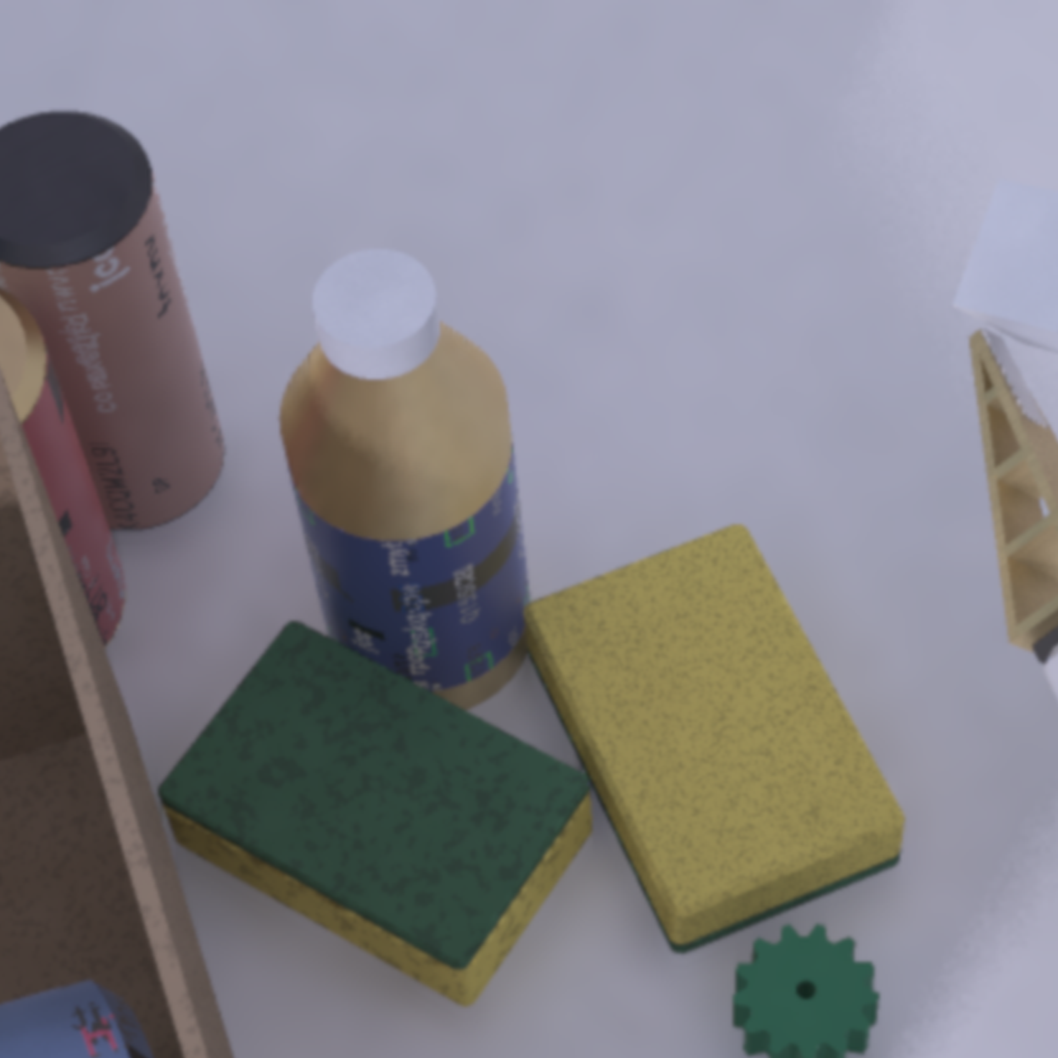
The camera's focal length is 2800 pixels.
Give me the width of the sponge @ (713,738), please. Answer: 71 millimetres
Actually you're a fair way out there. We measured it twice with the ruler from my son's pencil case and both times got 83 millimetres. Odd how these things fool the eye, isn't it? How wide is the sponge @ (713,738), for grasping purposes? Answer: It's 83 millimetres, as stated.
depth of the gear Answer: The depth is 858 millimetres.
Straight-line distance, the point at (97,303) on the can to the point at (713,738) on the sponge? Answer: Straight line: 235 millimetres.
